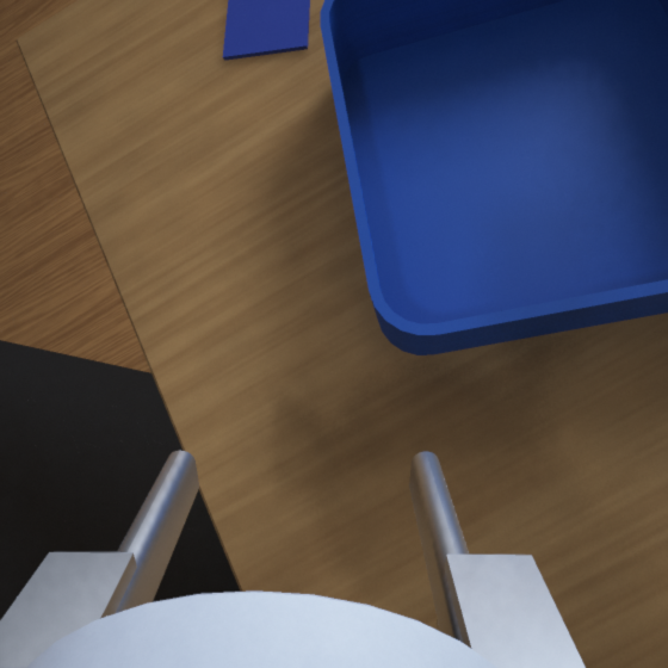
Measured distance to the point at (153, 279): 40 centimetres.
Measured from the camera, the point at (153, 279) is 40 centimetres away.
